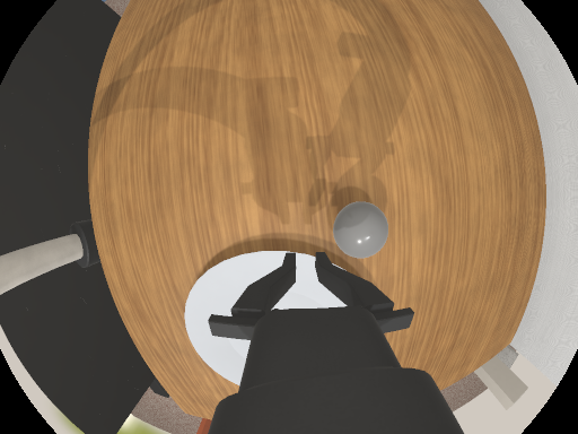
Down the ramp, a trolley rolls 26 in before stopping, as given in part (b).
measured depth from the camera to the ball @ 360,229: 6 in
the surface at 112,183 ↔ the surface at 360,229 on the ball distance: 14 in
